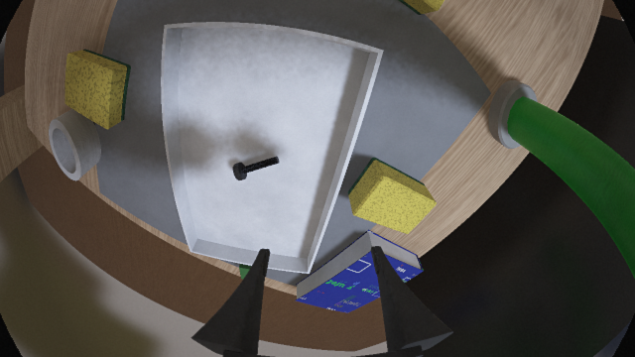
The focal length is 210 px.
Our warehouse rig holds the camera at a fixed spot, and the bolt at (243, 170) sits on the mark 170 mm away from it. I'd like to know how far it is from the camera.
170 mm

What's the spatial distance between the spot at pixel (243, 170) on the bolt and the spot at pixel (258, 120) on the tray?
43 mm

